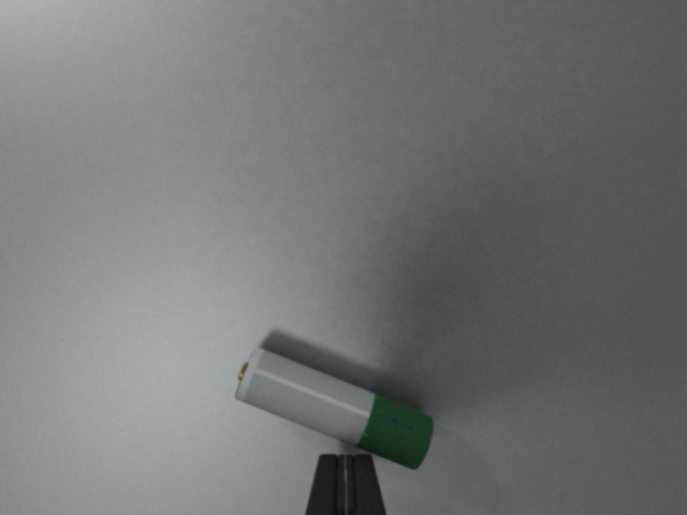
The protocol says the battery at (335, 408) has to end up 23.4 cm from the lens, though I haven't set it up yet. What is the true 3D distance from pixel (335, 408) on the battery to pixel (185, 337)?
A straight line from pixel (335, 408) on the battery to pixel (185, 337) would be 4.6 cm long.
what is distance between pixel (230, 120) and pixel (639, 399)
The direct distance between pixel (230, 120) and pixel (639, 399) works out to 13.1 cm.
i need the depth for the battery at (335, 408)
In camera coordinates, the battery at (335, 408) has a depth of 13.3 cm.
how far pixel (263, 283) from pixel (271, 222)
Straight-line distance, pixel (263, 283) to pixel (271, 222): 1.7 cm.
